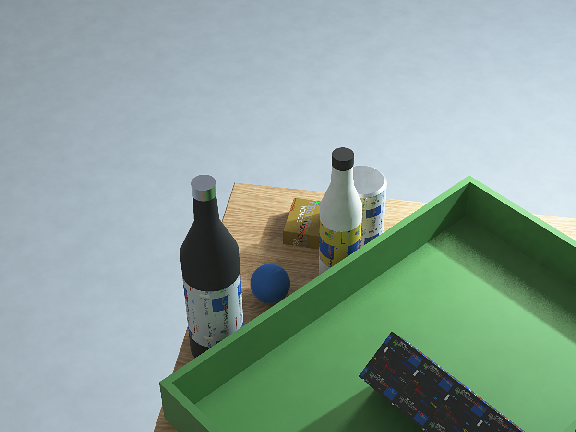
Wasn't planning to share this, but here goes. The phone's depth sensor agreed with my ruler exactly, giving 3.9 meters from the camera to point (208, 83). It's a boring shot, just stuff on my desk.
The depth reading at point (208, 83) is 3.9 meters.
